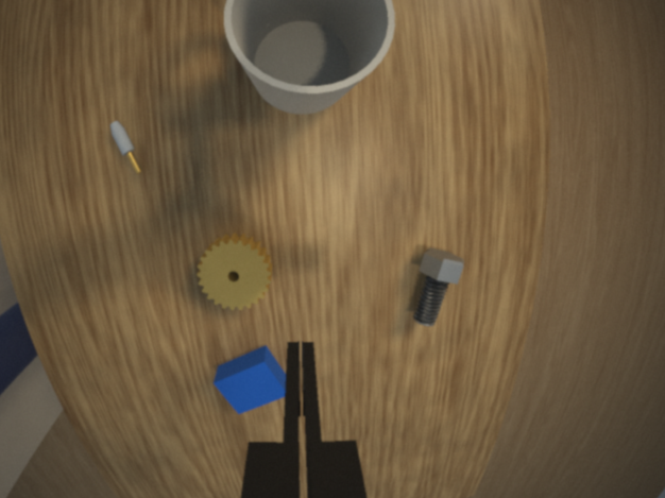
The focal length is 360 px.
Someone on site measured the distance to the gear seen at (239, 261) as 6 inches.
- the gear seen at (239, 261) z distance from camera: 6 inches
